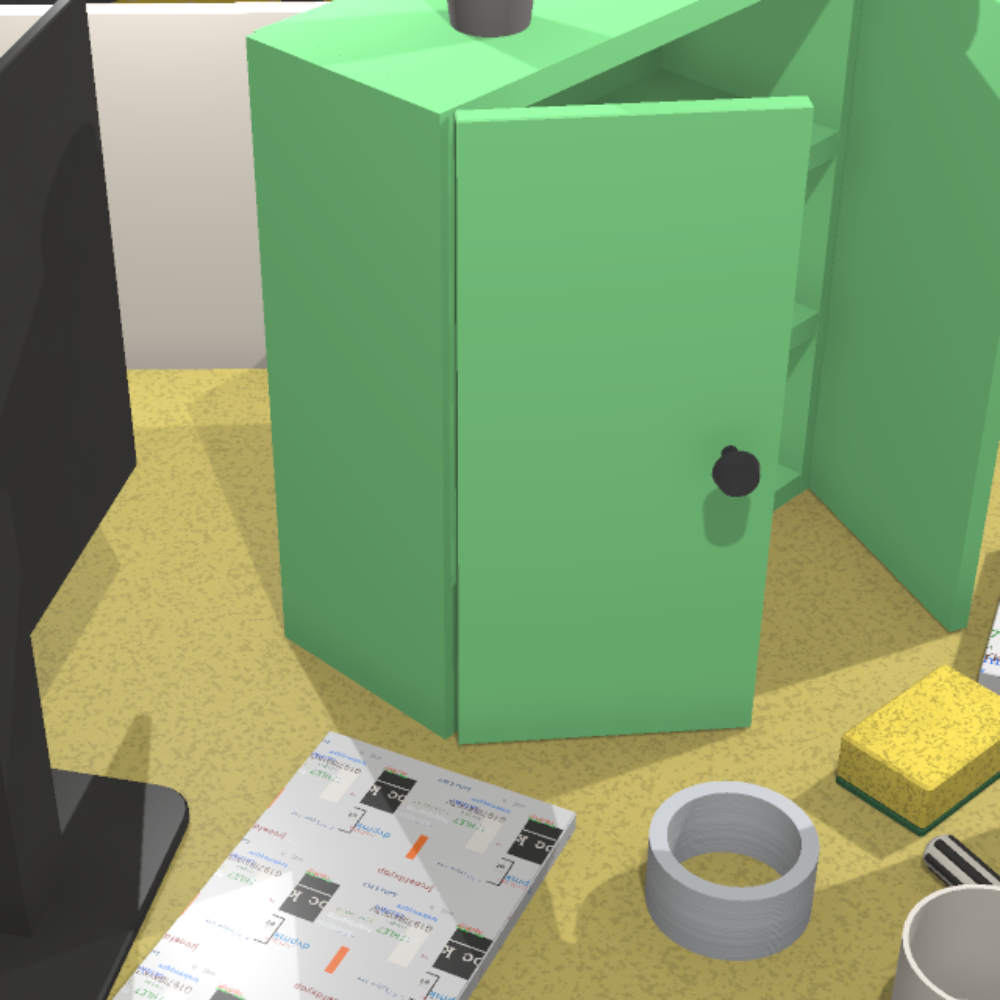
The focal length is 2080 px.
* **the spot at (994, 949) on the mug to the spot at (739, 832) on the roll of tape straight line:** 17.1 centimetres.
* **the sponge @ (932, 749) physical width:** 7.4 centimetres.
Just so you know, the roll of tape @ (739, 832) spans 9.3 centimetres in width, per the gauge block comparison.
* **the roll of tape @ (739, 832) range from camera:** 122.3 centimetres.
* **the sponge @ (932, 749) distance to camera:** 124.7 centimetres.
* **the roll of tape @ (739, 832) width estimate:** 9.3 centimetres.
